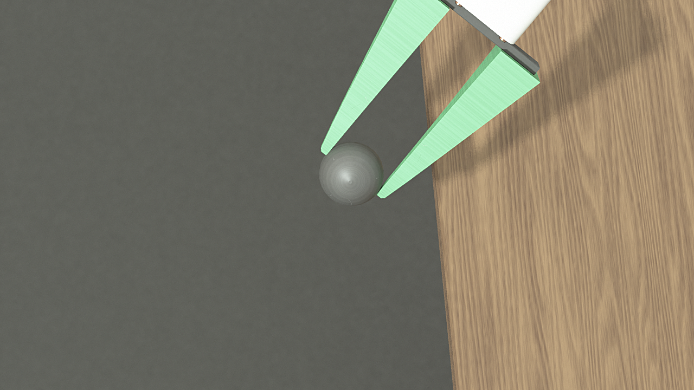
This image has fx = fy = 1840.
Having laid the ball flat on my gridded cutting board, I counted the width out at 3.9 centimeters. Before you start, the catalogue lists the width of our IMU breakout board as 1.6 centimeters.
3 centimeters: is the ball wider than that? Yep.
